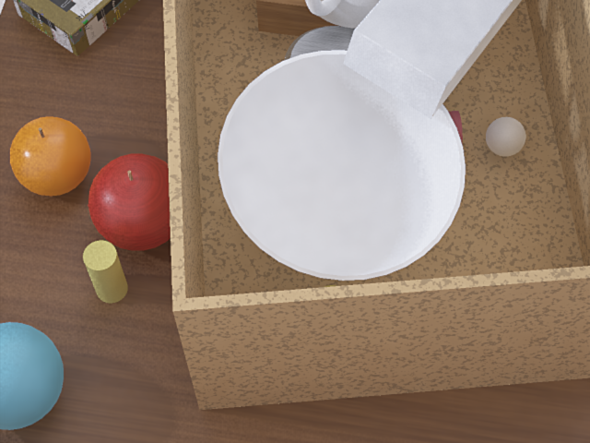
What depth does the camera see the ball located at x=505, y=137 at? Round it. 90 centimetres
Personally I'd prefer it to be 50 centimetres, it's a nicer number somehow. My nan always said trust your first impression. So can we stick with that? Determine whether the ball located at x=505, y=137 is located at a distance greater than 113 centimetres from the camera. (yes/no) no
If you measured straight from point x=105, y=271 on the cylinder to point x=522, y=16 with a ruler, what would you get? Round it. 42 centimetres
